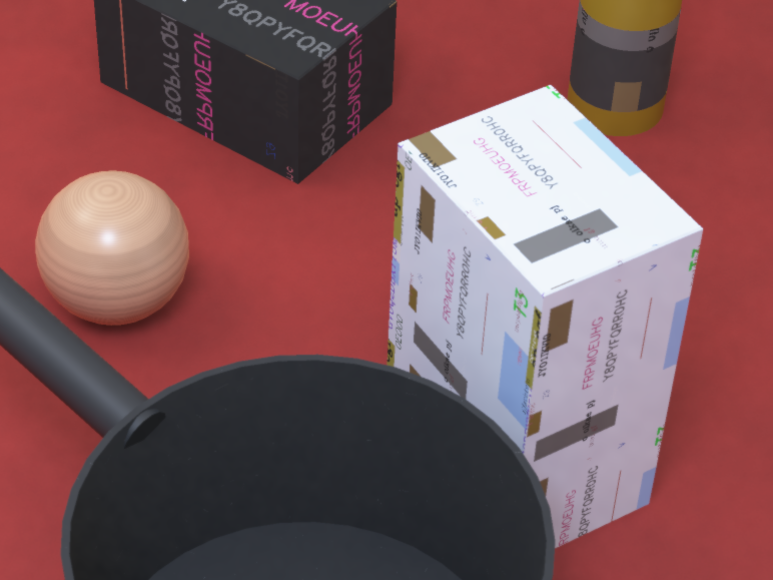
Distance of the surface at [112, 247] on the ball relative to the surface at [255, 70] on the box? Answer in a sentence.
I get 132 millimeters.

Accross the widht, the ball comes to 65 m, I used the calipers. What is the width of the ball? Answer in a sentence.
65 m can't be right. It looks like about 65 millimeters.

